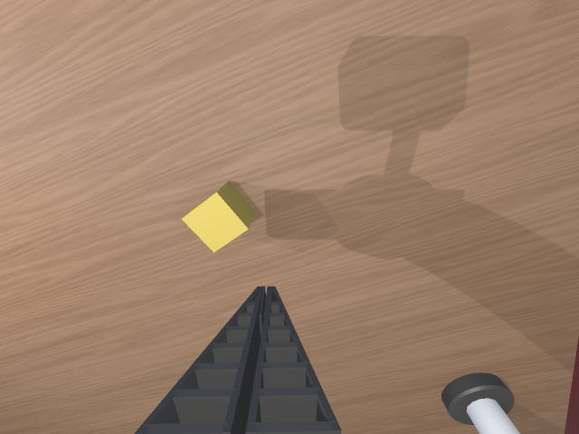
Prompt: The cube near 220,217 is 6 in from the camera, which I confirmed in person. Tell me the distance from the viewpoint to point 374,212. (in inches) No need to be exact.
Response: 7 in

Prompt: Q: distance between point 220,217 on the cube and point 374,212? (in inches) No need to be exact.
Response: 5 in

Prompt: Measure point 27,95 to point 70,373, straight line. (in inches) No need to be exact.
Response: 11 in

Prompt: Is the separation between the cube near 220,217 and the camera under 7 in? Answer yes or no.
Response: yes

